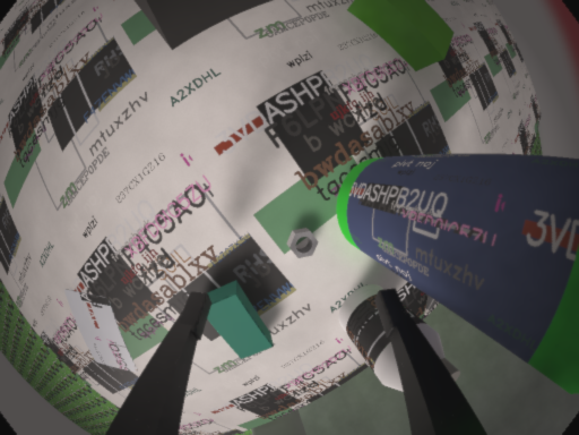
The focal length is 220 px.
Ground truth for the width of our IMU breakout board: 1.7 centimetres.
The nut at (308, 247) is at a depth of 13.6 centimetres.
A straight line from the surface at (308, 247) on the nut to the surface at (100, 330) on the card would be 19.1 centimetres long.
